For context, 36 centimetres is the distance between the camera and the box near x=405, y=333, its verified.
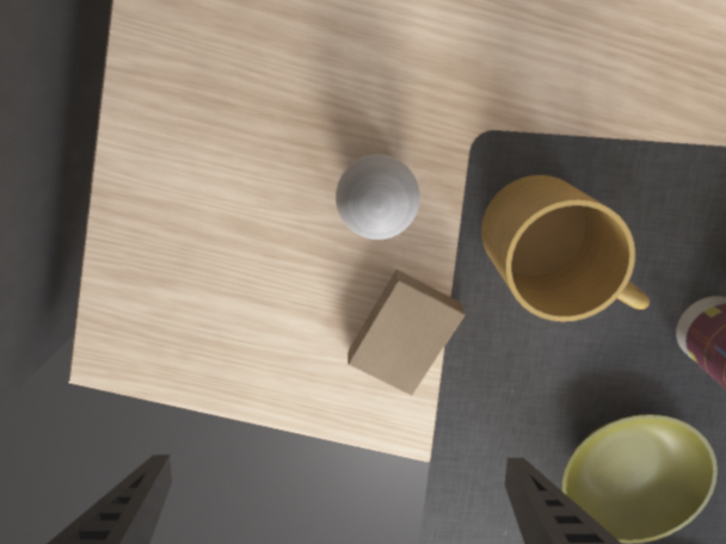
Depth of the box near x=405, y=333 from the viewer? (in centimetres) 36 centimetres
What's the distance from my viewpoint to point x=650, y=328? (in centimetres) 38.1 centimetres
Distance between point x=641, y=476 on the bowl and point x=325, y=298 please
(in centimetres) 23.2 centimetres
